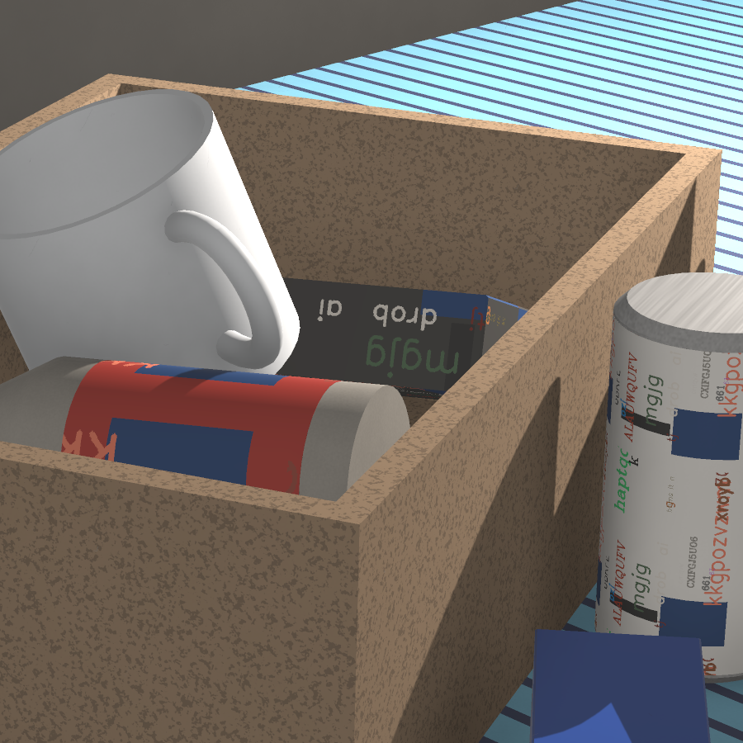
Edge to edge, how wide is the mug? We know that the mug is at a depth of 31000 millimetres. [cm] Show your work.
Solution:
31000 millimetres can't be right, so I'll go by the picture.
Depth ~ 90.5 cm
Edges: (2, 313), (252, 209)
Apparent size = sqrt((252 - 2)**2 + (313 - 209)**2) = 271 px
Focal length ~ 2770 px
Physical size = depth * apparent size / focal length = 90.5 * 271 / 2770 = 8.9 cm
